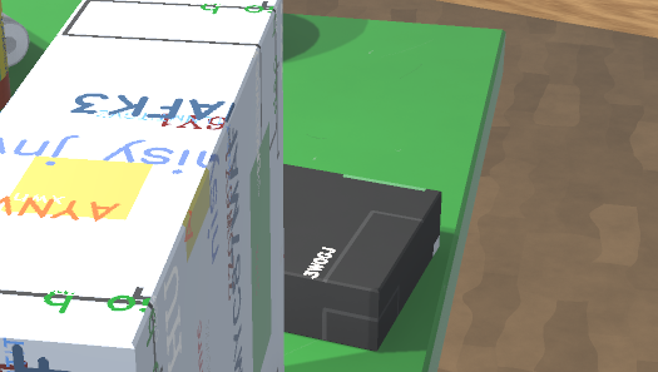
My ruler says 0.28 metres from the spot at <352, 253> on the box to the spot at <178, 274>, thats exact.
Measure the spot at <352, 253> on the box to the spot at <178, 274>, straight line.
A straight line from the spot at <352, 253> on the box to the spot at <178, 274> would be 0.28 metres long.
